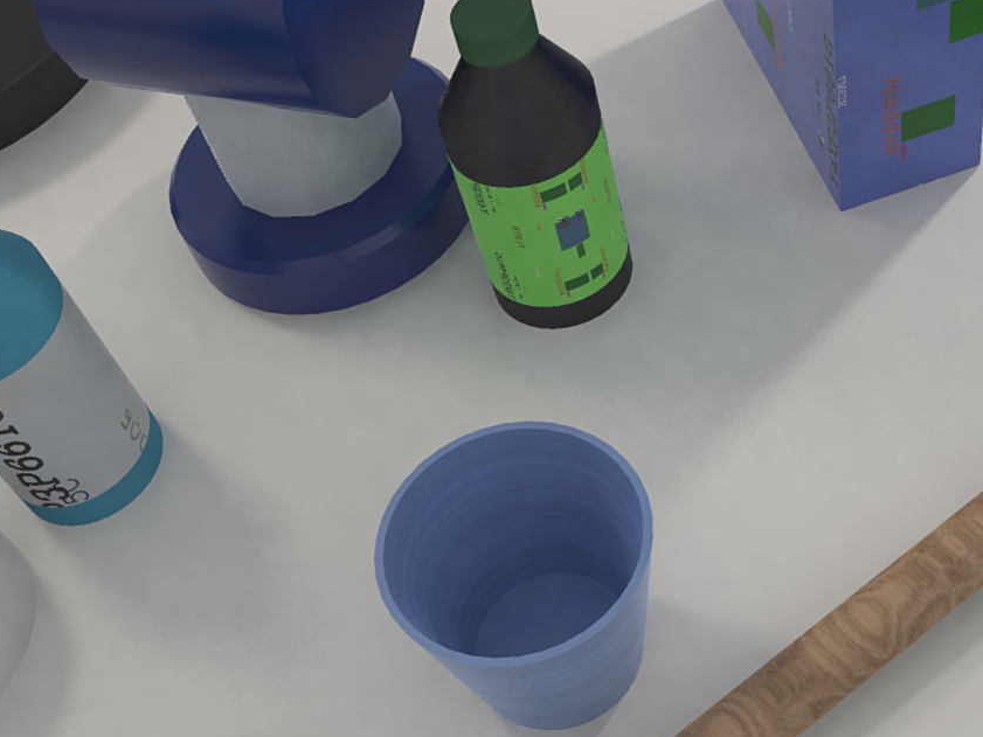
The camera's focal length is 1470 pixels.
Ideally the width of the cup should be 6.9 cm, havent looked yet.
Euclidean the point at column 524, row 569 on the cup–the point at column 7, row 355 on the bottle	20.4 cm
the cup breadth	9 cm
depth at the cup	54.4 cm
